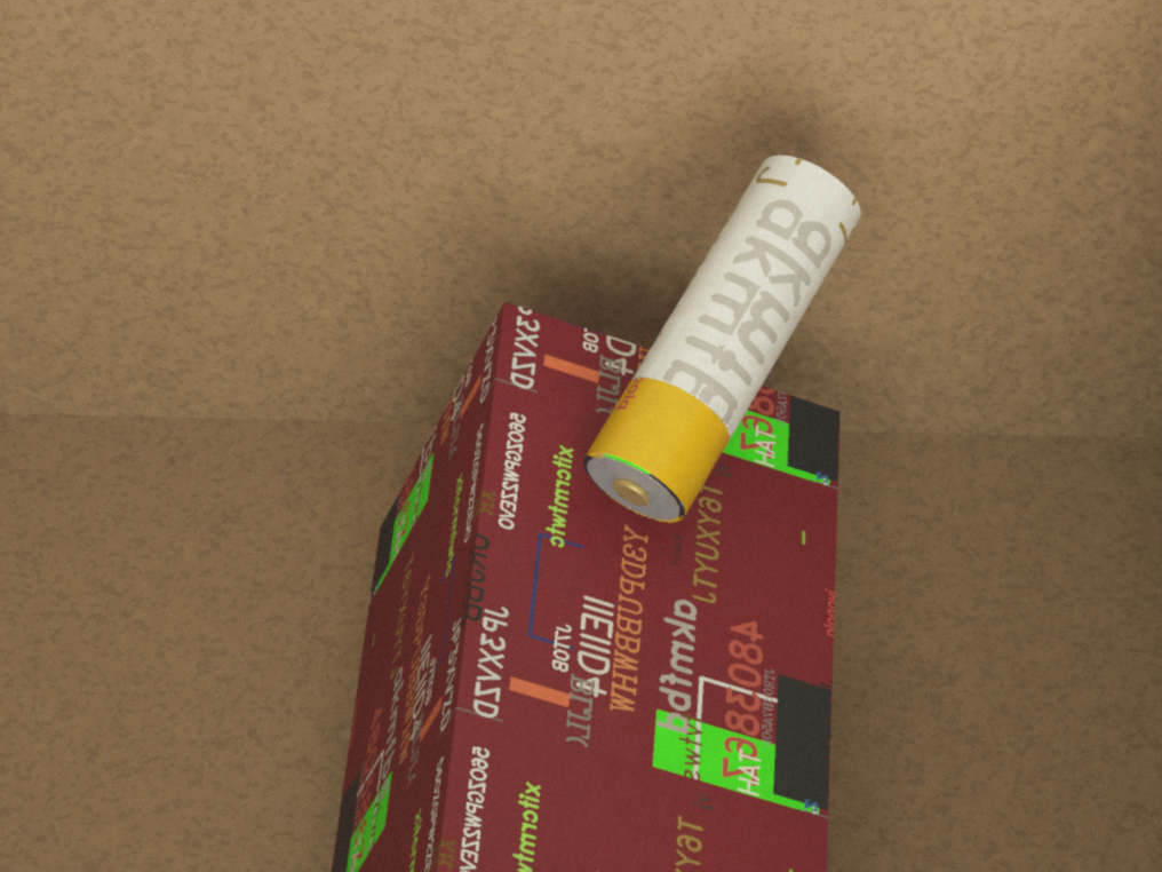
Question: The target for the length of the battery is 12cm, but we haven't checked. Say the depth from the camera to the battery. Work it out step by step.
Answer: Actual size ≈ 7.3 cm
Edges: (623, 505), (824, 170)
Size in the image = √((824 - 623)² + (505 - 170)²) = 391 px
Focal length ≈ 3740 px
Depth = focal length × actual size / size in the image = 3740 × 7.3 / 391 = 69.8 cm
